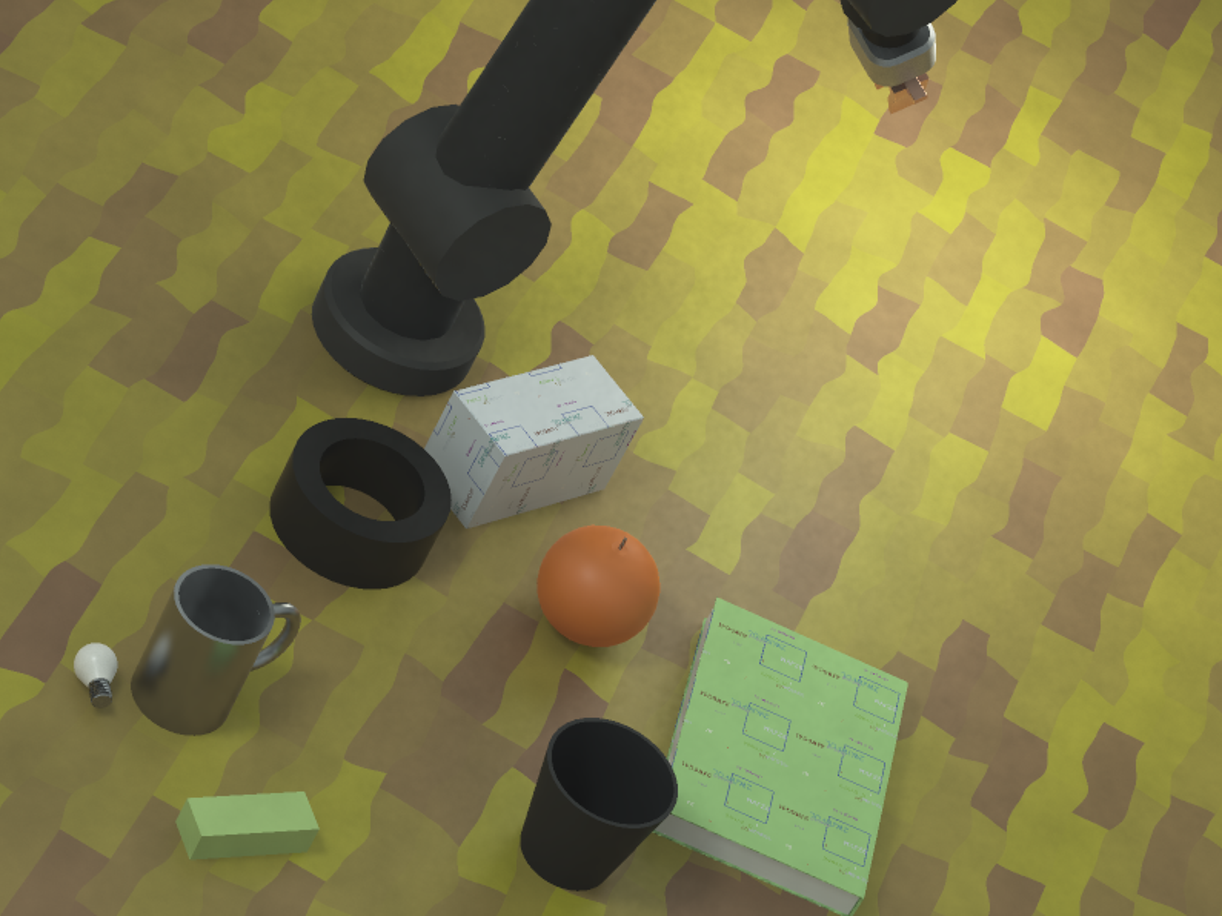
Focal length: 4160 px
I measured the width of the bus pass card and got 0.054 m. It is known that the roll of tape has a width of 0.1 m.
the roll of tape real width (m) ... 0.1
